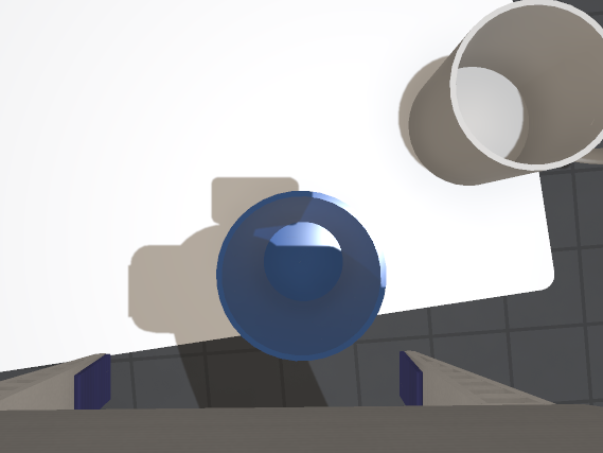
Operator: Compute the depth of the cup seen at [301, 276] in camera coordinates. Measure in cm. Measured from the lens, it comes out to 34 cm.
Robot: 34 cm
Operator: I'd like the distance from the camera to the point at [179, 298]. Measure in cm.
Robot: 34.7 cm
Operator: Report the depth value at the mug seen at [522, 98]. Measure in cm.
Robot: 33.5 cm
